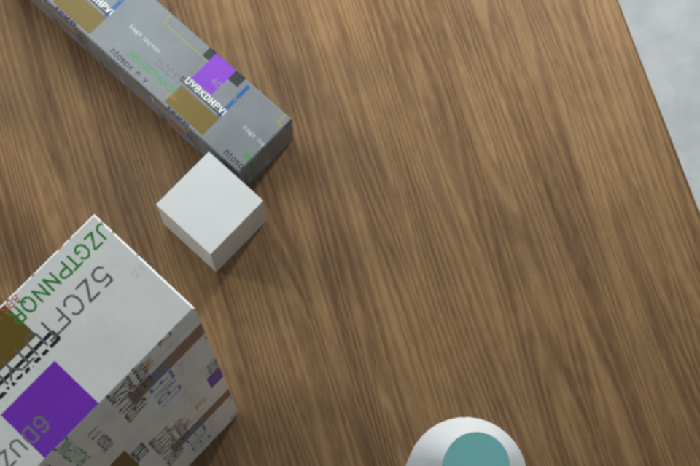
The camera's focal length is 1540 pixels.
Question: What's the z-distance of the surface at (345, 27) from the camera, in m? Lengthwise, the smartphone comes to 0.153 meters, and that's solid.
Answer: About 0.956 meters

